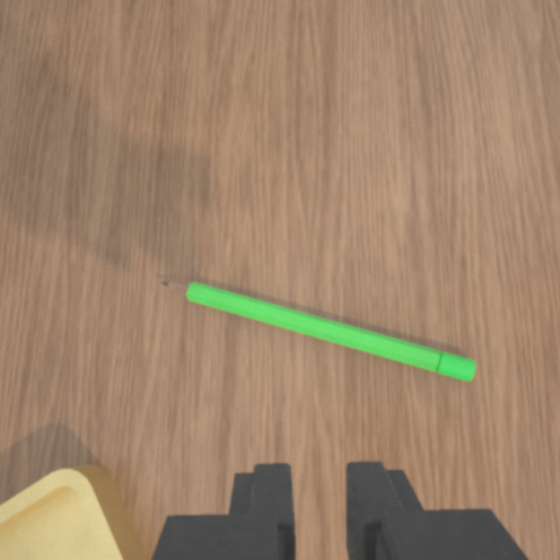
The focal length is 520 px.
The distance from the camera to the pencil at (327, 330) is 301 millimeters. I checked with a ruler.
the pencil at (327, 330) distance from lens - 301 millimeters
